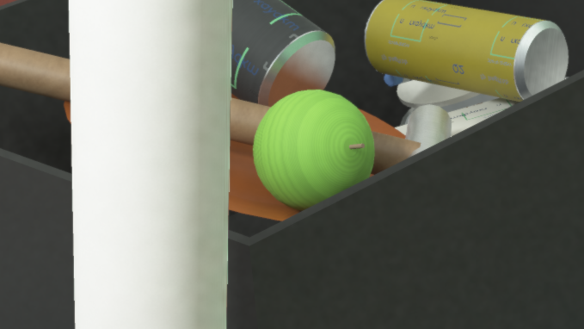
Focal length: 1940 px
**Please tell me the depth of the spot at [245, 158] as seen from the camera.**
approximately 1.161 m

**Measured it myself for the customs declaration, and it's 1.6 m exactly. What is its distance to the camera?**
1.6 m

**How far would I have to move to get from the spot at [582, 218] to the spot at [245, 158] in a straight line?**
approximately 0.284 m

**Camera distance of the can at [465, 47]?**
approximately 1.693 m

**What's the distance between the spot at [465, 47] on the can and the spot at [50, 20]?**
approximately 0.385 m

